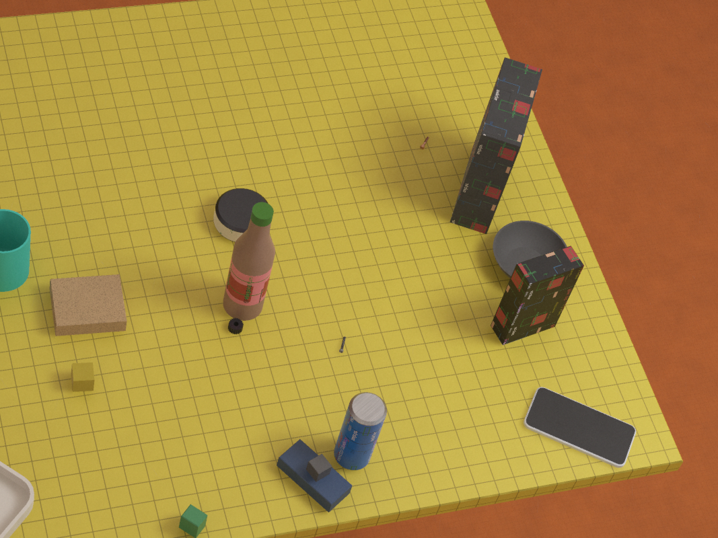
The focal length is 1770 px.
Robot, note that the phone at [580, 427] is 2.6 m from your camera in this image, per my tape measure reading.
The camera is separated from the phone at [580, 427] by 2.6 m.
